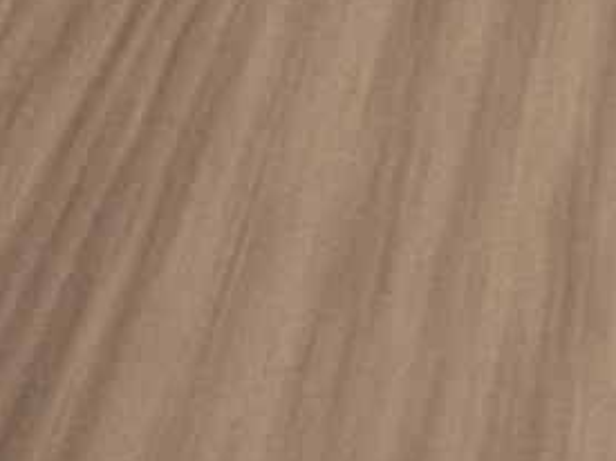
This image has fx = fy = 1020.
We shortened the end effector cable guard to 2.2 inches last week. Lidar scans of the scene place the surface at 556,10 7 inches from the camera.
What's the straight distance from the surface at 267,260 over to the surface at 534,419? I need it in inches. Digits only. 2
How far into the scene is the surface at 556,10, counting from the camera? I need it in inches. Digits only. 7
